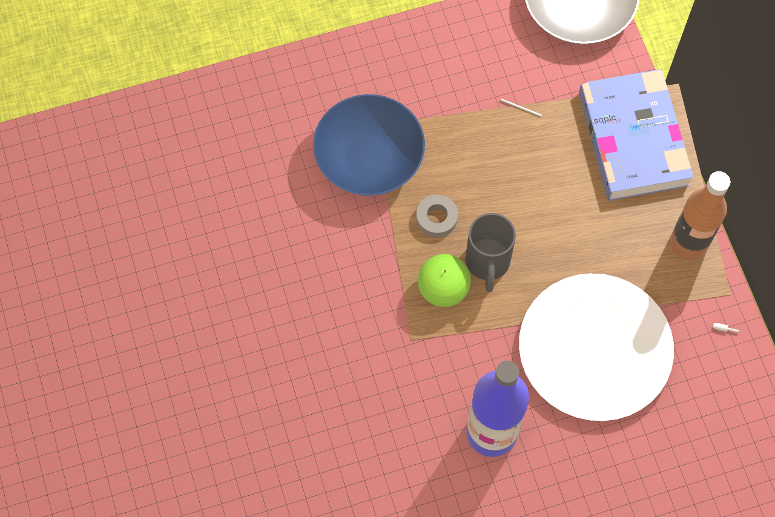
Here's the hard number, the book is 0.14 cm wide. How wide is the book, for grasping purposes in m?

0.14 cm can't be right. It looks like about 0.14 m.

